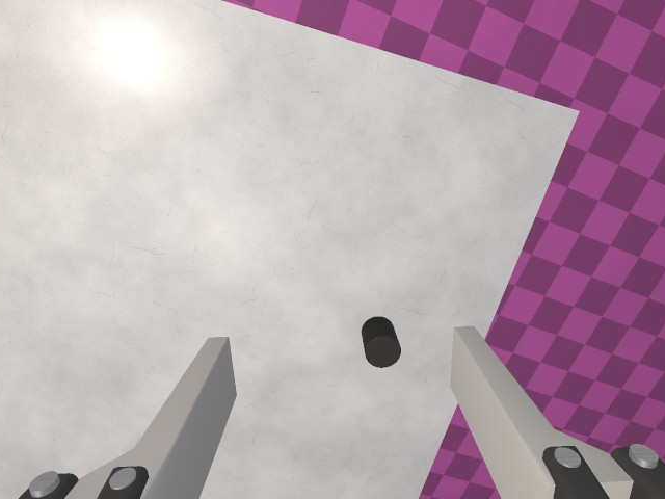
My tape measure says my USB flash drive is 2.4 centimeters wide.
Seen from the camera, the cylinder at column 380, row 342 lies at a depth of 25.2 centimeters.
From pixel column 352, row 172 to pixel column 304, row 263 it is 6.9 centimeters.
